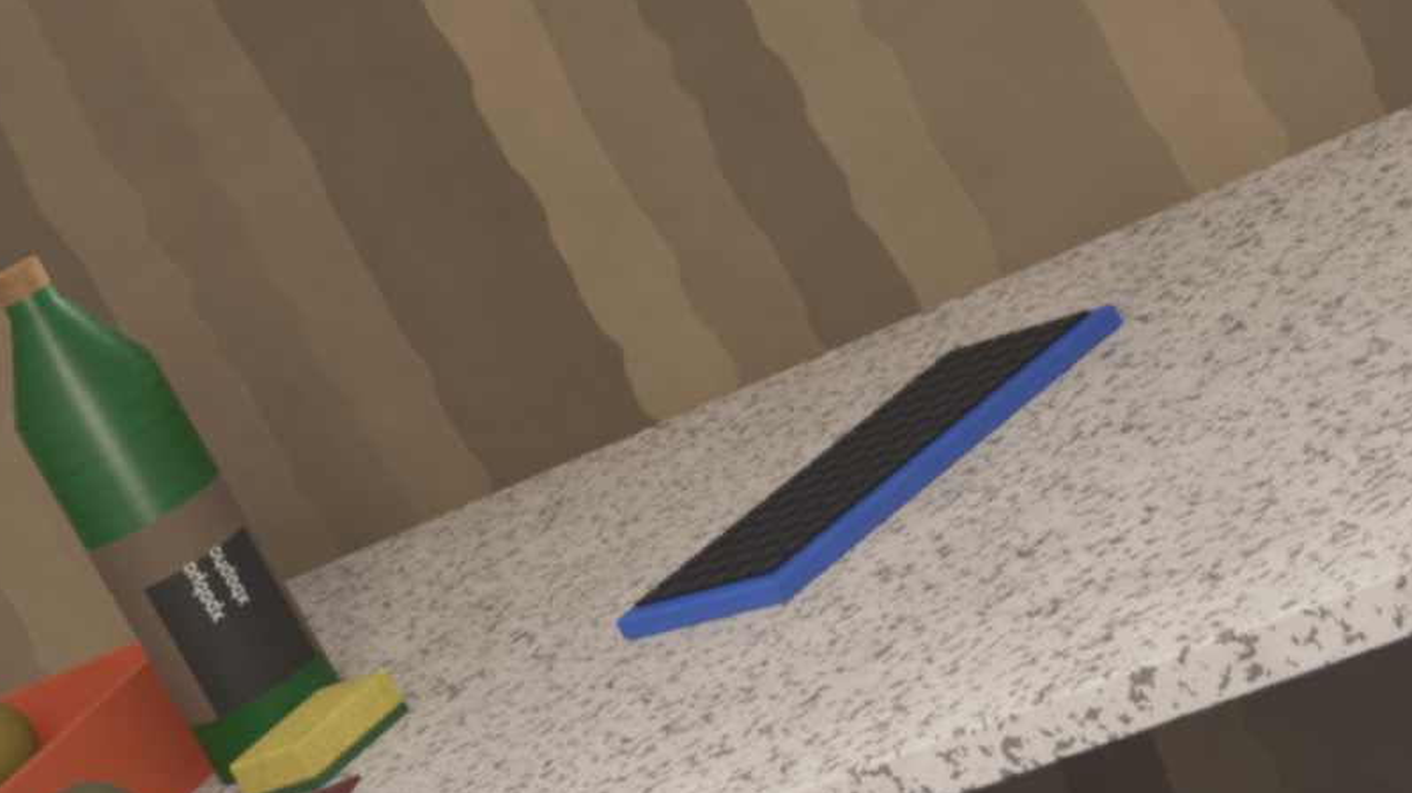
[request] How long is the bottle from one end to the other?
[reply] ~0.29 meters
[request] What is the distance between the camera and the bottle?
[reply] ~2.68 meters
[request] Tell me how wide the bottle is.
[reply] ~0.09 meters
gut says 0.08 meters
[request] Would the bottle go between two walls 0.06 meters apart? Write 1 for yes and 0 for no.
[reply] 0
